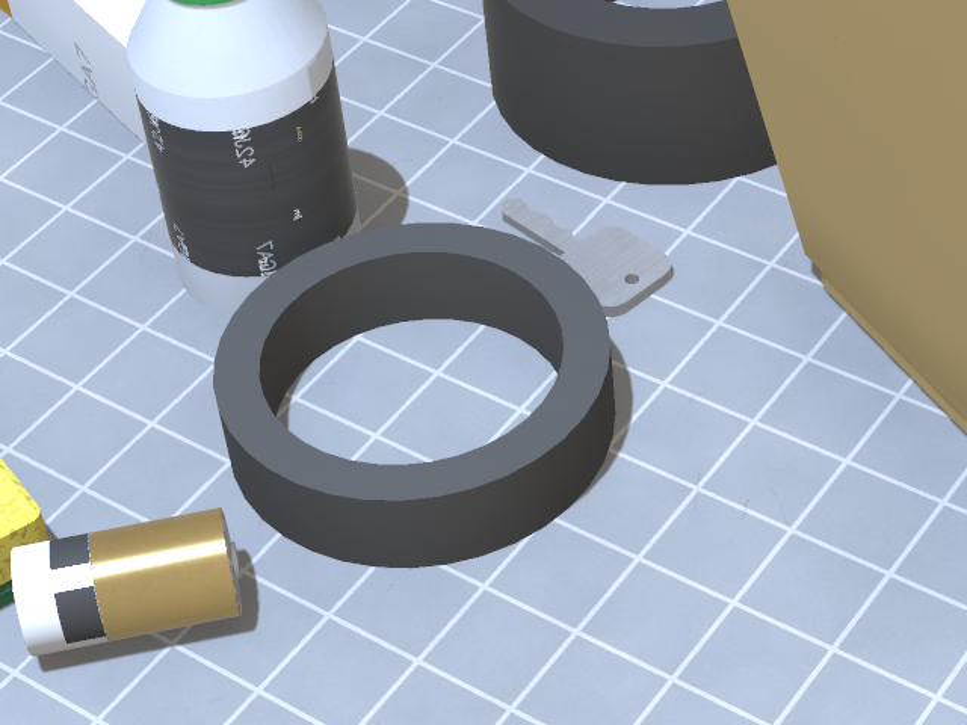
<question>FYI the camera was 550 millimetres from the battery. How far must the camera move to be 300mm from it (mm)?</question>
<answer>250mm.</answer>
